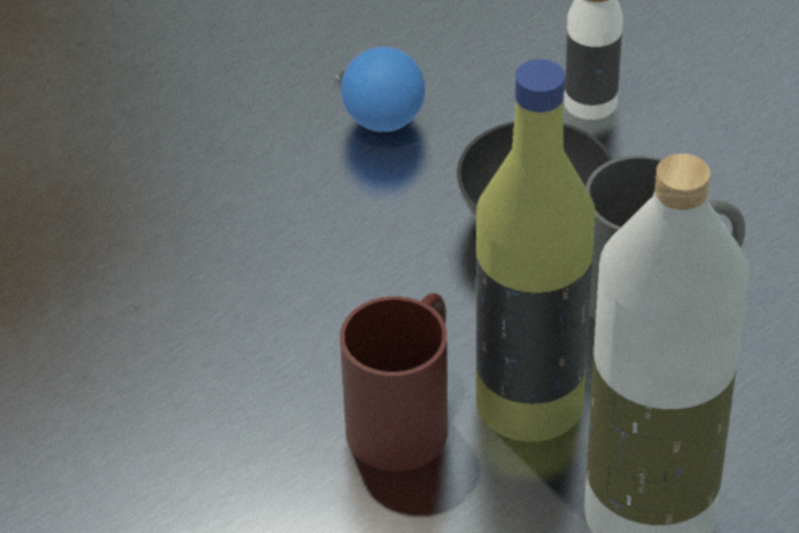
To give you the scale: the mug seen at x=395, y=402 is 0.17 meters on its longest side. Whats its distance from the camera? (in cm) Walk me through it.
True size = 17.0 cm, as given
Edge pixels: (393, 296), (393, 470)
Apparent size = 470 - 296 = 174 px
Focal length ≈ 2180 px
Distance = focal length · true size / apparent size = 2180 · 17.0 / 174 = 213.0 cm
